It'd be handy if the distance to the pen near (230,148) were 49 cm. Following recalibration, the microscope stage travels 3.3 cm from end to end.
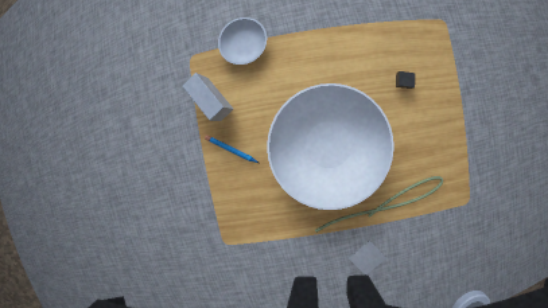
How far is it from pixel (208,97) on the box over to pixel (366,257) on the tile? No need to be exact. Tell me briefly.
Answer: They're about 36 cm apart.
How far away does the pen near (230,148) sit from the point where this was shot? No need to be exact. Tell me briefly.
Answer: The pen near (230,148) sits about 45 cm away.
